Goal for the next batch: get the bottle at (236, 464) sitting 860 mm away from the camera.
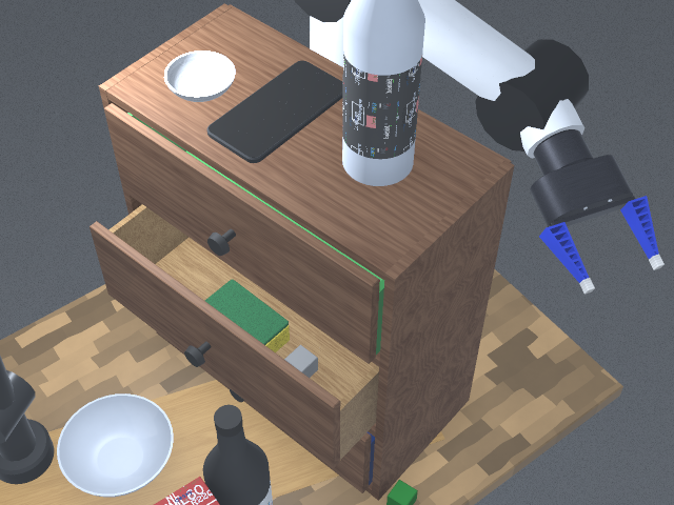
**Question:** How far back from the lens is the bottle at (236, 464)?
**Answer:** approximately 1122 mm

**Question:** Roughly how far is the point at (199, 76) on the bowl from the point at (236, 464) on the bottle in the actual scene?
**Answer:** approximately 443 mm

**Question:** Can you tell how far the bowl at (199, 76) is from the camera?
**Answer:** approximately 1163 mm

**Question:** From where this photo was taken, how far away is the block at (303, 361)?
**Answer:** approximately 1247 mm

